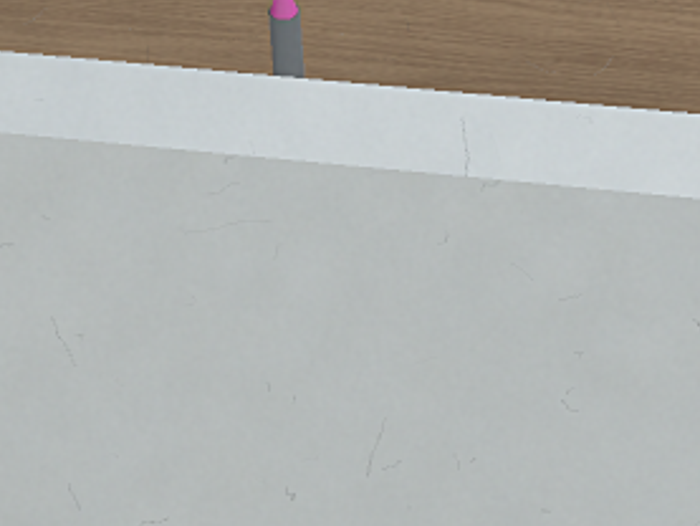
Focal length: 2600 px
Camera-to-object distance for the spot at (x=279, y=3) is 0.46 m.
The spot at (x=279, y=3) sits 0.46 m from the camera.
